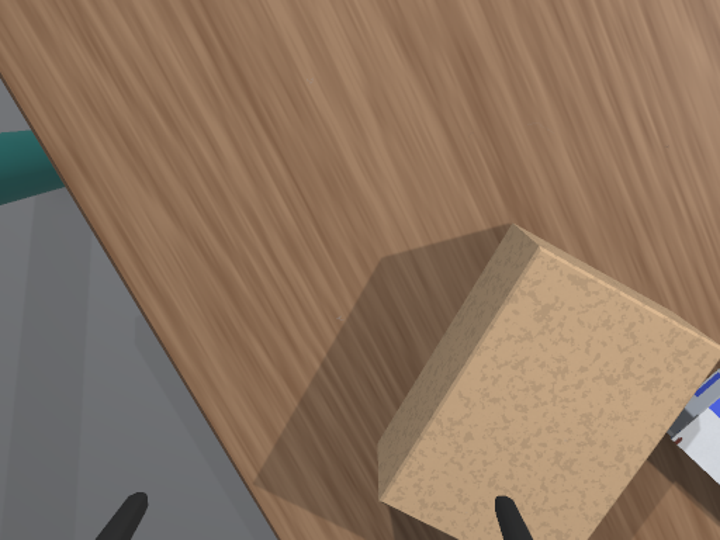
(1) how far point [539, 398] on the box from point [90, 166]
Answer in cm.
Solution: 14.9 cm.
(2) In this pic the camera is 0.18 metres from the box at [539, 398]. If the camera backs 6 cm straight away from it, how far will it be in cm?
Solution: 24 cm.
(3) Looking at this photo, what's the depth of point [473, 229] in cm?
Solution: 20.4 cm.
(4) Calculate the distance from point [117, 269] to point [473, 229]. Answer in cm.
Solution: 11.1 cm.
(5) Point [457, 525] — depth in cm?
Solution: 19 cm.
